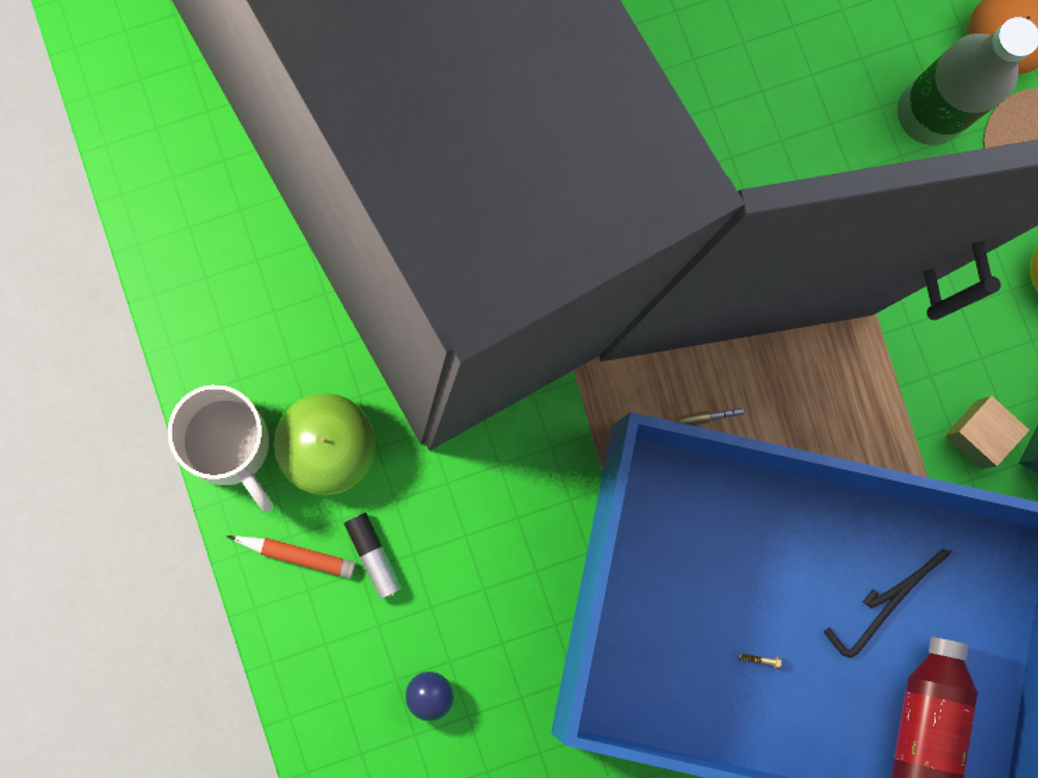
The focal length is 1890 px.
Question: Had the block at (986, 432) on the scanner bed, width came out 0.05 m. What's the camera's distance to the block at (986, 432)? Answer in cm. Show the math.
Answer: Real size = 5.0 cm (given)
Opposite edges: (965, 413), (1008, 452)
Apparent size = sqrt((1008 - 965)**2 + (452 - 413)**2) = 58 px
Distance = focal length * real size / apparent size = 1890 * 5.0 / 58 = 162.9 cm
